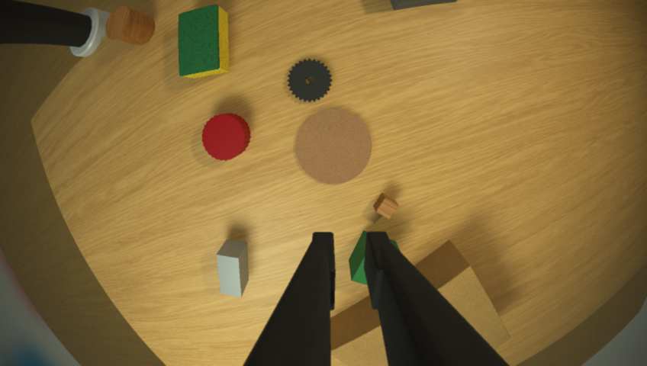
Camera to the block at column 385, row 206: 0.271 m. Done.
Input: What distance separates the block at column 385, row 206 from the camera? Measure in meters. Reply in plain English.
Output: 0.271 m from the camera.
